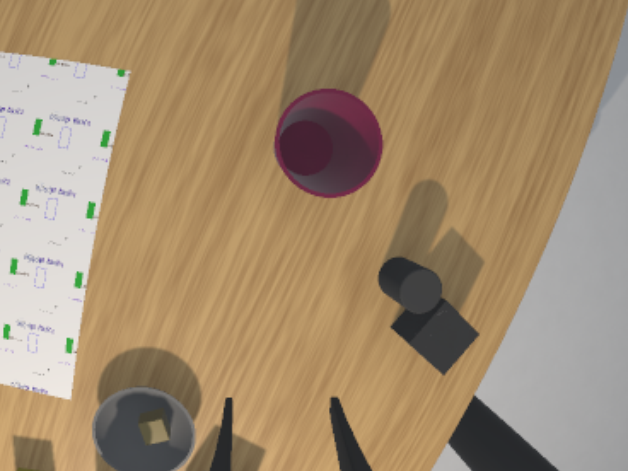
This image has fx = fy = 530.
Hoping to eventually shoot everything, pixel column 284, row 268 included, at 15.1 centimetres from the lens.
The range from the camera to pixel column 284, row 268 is 45.3 centimetres.
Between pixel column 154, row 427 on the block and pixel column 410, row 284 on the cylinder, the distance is 25 centimetres.
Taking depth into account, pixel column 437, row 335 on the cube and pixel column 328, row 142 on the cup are 18.8 centimetres apart.
